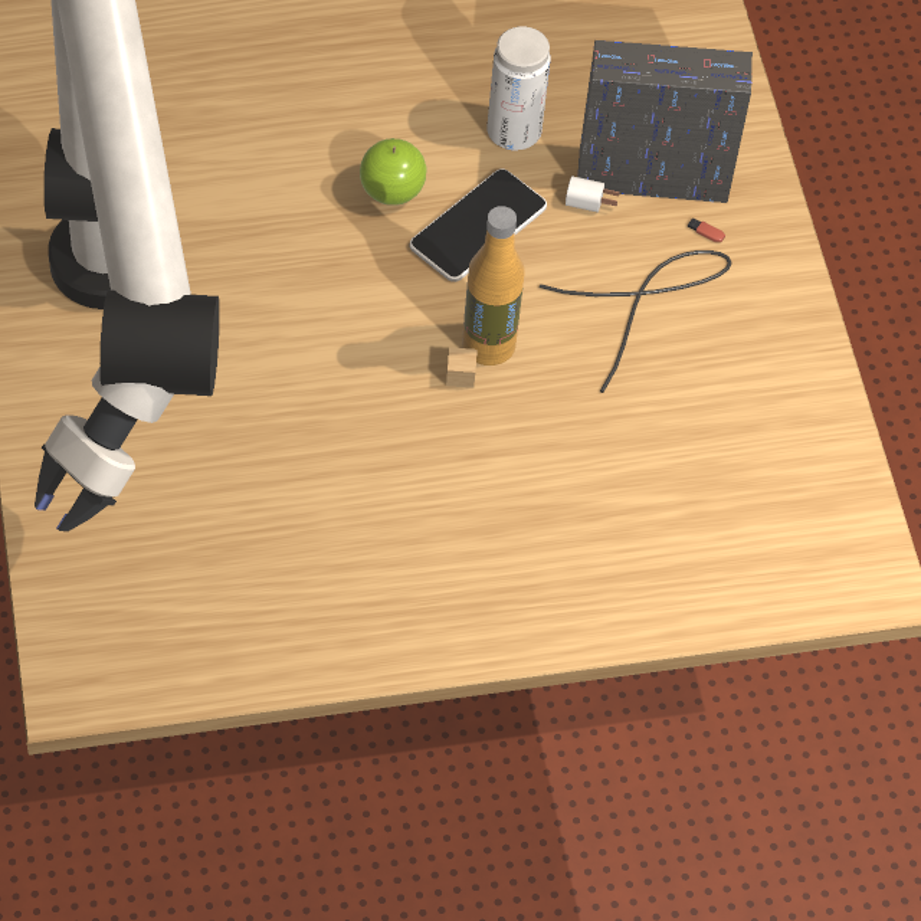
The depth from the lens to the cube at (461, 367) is 307cm.
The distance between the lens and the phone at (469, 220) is 320cm.
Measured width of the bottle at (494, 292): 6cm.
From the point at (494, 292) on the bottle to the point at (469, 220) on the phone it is 25cm.
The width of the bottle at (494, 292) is 6cm.
